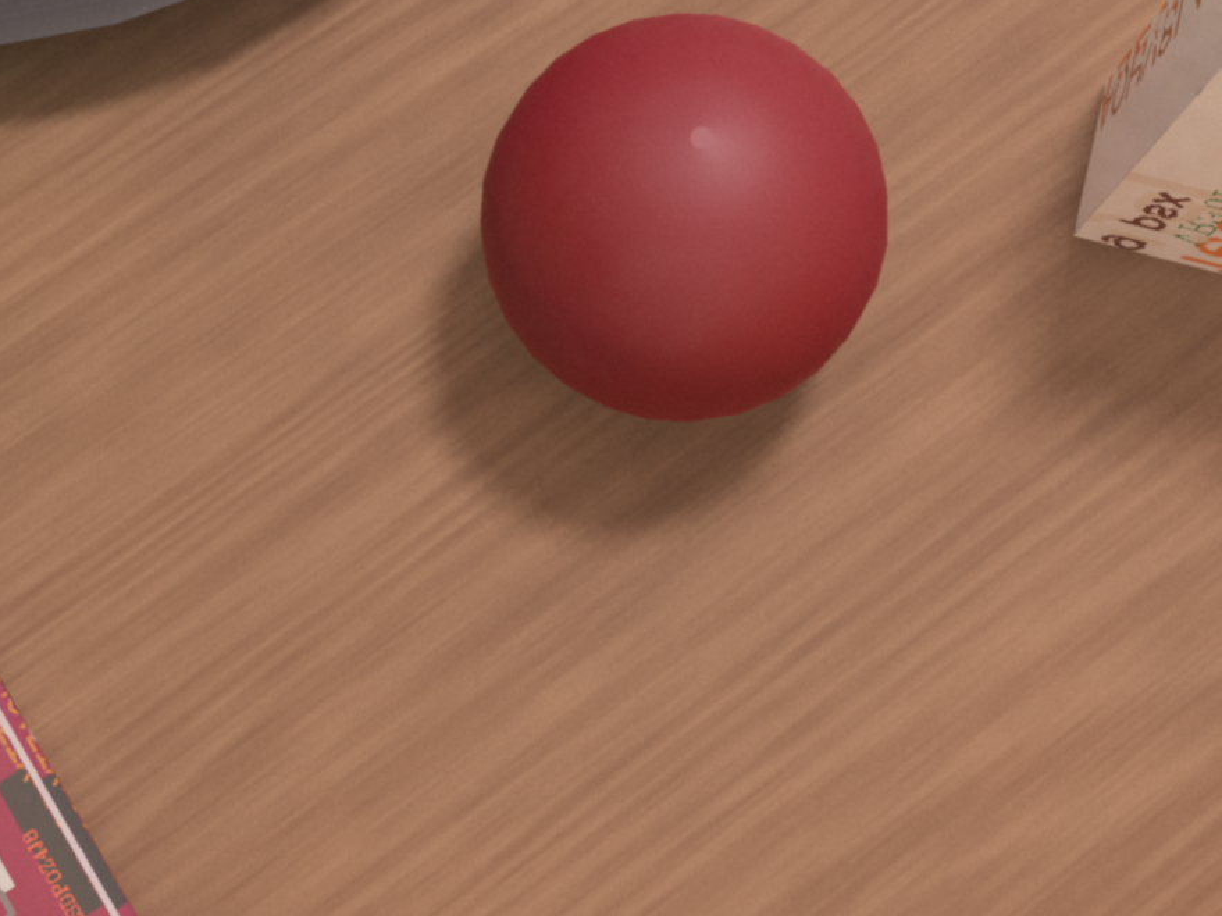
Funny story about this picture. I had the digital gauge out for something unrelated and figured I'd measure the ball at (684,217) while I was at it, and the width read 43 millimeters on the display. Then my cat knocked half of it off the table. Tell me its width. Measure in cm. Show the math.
Real span = 4.3 cm (as stated)
Answer: 4.3 cm
